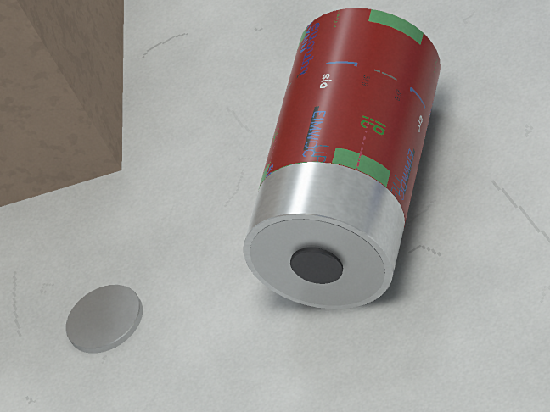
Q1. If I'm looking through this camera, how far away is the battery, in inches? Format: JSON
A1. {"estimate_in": 21.5}

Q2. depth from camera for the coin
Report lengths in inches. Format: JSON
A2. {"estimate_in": 23.1}

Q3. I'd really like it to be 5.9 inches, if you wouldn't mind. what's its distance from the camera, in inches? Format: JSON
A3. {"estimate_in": 23.1}

